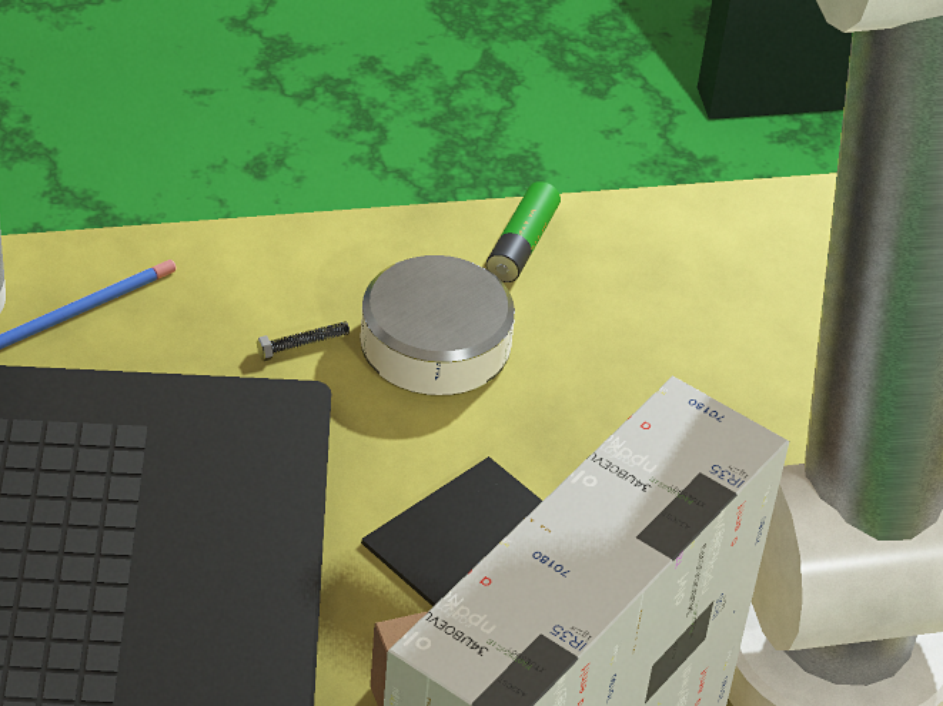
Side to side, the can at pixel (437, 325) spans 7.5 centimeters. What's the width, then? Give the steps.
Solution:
True size ≈ 7.5 cm, as given
No estimate is needed, so the answer is 7.5 cm.
